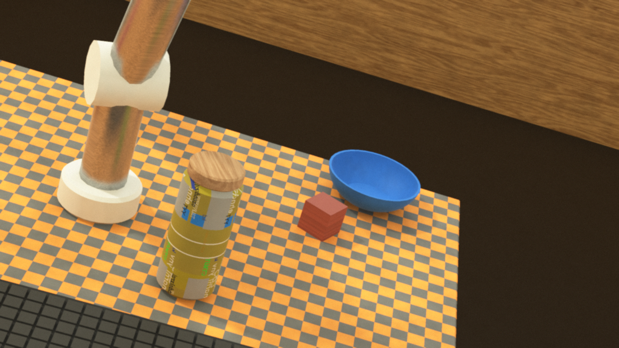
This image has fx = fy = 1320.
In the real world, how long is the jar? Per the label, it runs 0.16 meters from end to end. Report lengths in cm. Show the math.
True span = 16.0 cm (from the question)
There's nothing to calculate: the length is 16.0 cm.
